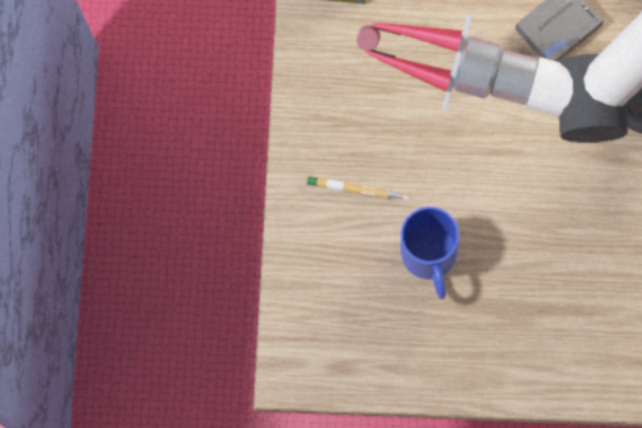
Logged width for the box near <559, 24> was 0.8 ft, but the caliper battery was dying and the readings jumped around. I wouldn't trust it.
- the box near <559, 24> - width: 0.3 ft
